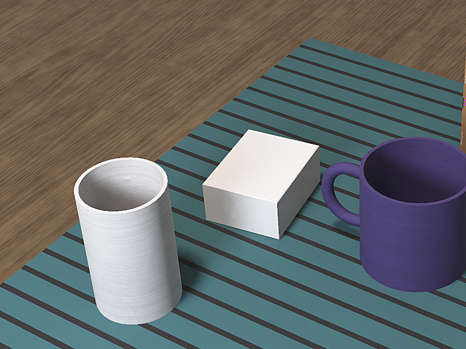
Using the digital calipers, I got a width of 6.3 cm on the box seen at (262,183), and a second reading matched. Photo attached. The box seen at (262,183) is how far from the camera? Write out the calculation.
Real span = 6.3 cm, as given
Edge pixels: (214, 169), (309, 195)
Apparent span = √((309 − 214)² + (195 − 169)²) = 98 px
Focal length ≈ 1070 px
Depth = focal length × real span ÷ apparent span = 1070 × 6.3 ÷ 98 = 68.8 cm
